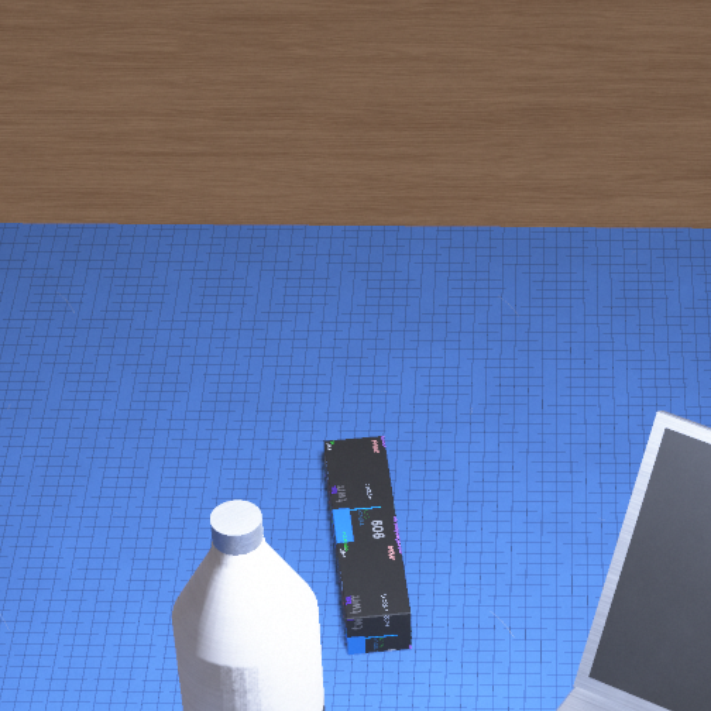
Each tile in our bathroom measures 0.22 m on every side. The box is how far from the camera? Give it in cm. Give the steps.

Physical size ≈ 4.8 cm
Edge pixels: (334, 549), (400, 540)
Apparent size = √((400 − 334)² + (549 − 540)²) = 67 px
Focal length ≈ 2580 px
Depth = focal length × physical size / apparent size = 2580 × 4.8 / 67 = 184.8 cm
